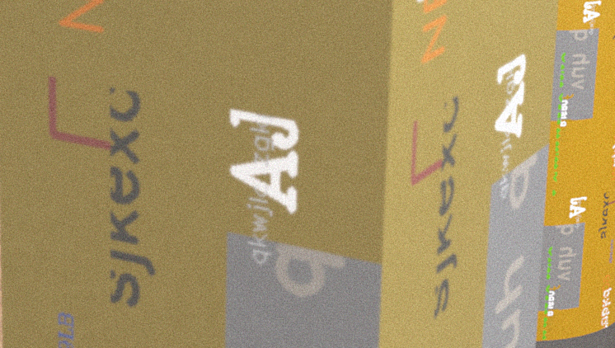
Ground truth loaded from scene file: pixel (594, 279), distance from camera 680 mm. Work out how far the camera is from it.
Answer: 680 mm from the camera.
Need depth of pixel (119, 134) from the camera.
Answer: 405 mm.
